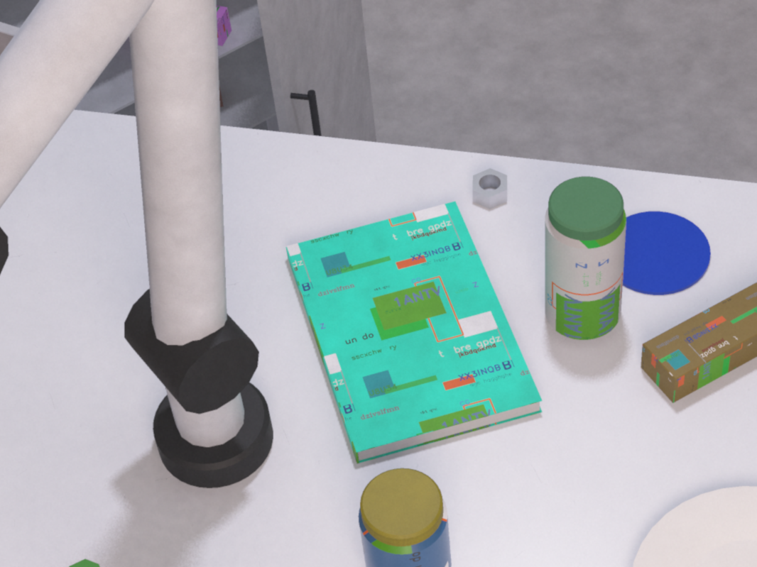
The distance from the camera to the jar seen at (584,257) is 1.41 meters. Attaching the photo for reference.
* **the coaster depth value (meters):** 1.55
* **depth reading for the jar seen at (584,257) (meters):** 1.41
